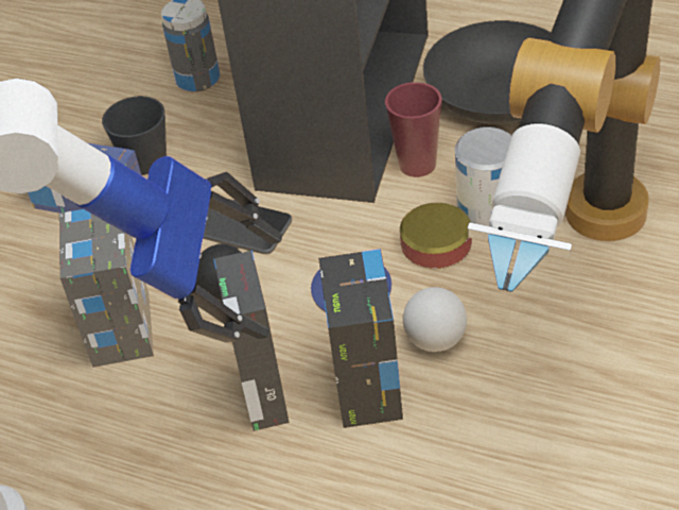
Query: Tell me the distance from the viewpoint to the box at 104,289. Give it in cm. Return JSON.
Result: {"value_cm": 134.9}
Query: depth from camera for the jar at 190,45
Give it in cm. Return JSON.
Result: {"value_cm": 170.4}
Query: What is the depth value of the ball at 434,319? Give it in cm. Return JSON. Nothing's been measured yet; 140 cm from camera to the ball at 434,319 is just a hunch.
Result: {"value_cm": 135.4}
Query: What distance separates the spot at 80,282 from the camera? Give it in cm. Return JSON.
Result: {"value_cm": 133.5}
